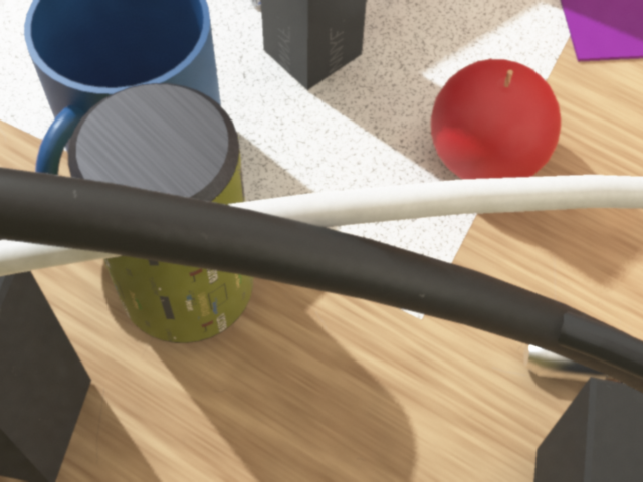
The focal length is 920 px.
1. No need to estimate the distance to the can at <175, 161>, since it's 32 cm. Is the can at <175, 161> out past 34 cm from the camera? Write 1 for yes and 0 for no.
0
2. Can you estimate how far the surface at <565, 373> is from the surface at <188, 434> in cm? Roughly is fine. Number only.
16
